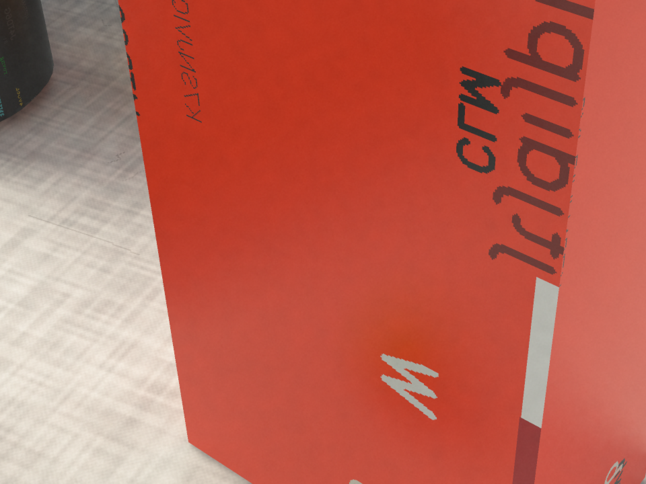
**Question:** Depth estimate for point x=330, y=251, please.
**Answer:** 226 millimetres

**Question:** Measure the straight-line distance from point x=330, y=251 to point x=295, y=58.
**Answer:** 41 millimetres

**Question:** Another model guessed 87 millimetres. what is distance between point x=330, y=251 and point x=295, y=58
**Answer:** 41 millimetres

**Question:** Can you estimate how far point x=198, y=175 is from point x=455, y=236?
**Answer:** 66 millimetres

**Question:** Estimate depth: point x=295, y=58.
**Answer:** 203 millimetres

